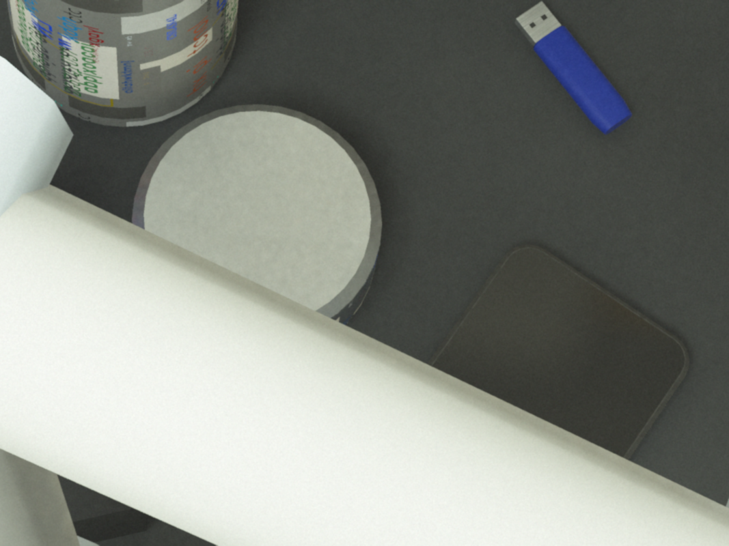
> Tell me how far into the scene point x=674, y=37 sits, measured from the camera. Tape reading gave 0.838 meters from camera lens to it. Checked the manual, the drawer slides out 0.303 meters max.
The stated value is 0.838 meters.
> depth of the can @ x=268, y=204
The camera is 0.785 meters from the can @ x=268, y=204.
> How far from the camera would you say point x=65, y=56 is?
Depth: 0.773 meters.
